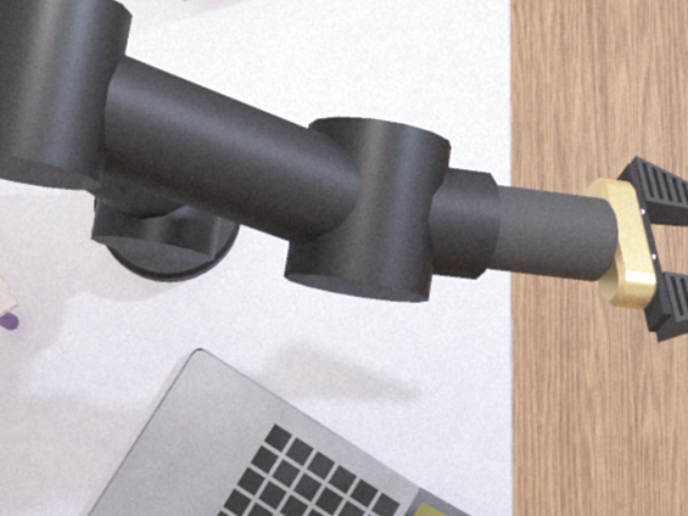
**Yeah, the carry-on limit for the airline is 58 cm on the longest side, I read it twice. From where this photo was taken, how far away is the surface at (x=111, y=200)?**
It's 90.1 cm away.

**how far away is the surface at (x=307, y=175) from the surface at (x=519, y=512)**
Around 132.3 cm, point to point.

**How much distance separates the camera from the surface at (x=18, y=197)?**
It's roughly 112.5 cm from the lens.

